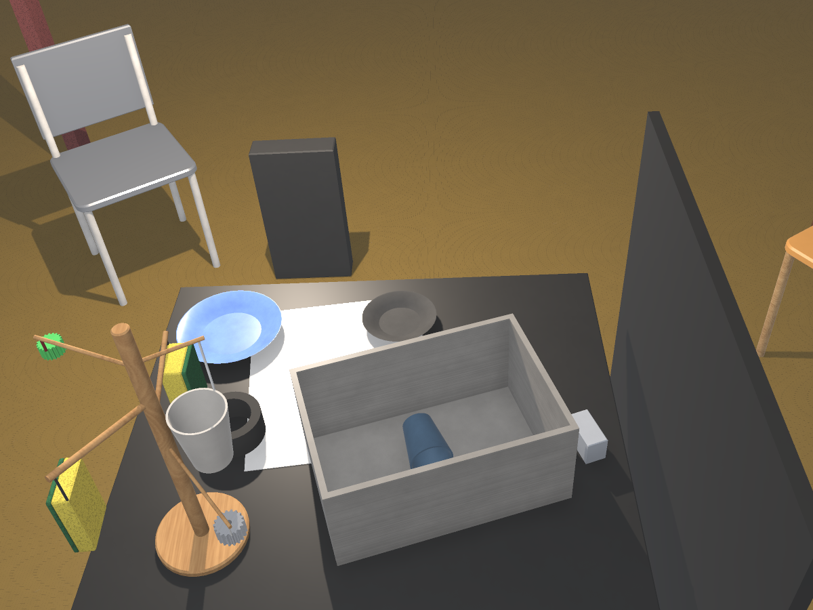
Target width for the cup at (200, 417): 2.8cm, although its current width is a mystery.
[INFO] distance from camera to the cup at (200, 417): 115.7cm
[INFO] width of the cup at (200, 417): 7.3cm
